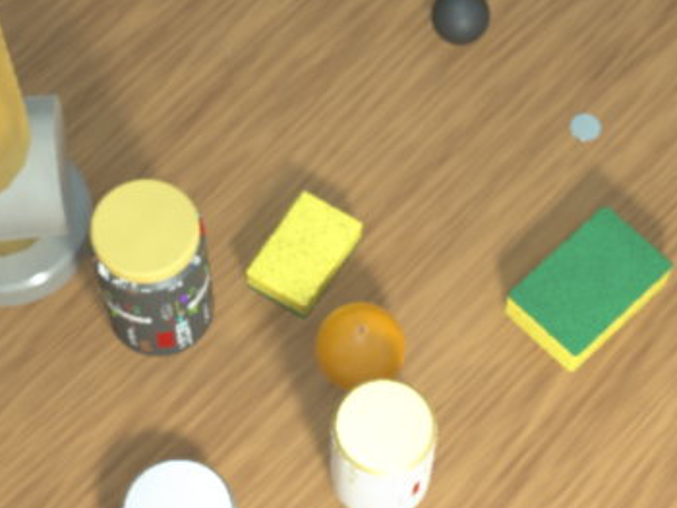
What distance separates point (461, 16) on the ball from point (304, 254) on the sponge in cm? Approx. 25 cm
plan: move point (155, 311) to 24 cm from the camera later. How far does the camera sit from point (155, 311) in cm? Approx. 130 cm
